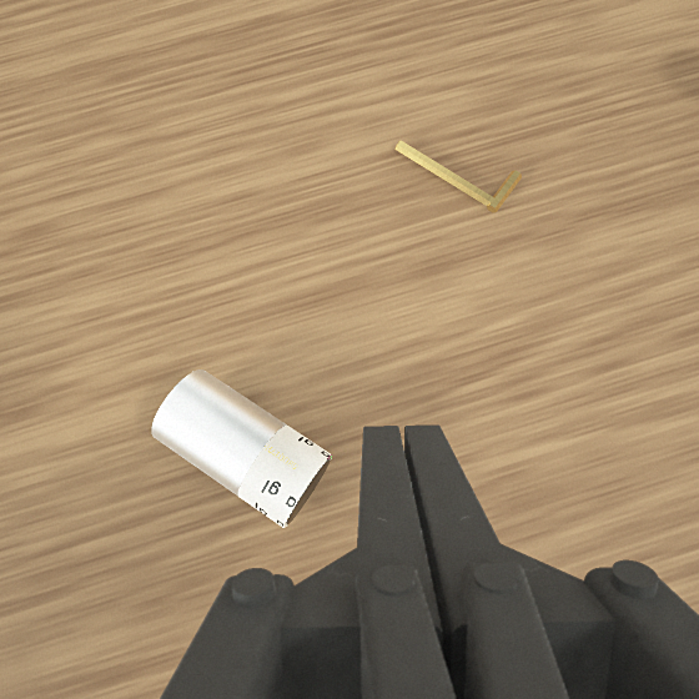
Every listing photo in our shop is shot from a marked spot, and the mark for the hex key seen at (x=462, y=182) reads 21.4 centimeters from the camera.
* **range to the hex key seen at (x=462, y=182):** 21.4 centimeters
